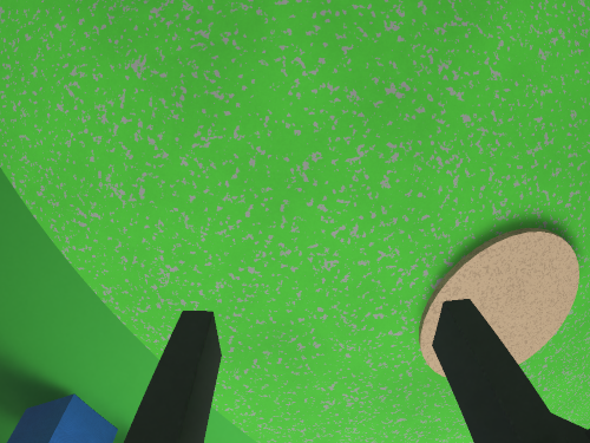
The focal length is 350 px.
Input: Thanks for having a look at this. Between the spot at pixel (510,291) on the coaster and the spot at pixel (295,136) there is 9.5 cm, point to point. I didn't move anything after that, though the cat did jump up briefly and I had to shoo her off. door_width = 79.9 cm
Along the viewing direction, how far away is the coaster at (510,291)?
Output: 11.3 cm
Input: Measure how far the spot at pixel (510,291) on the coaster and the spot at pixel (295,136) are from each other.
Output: 9.5 cm
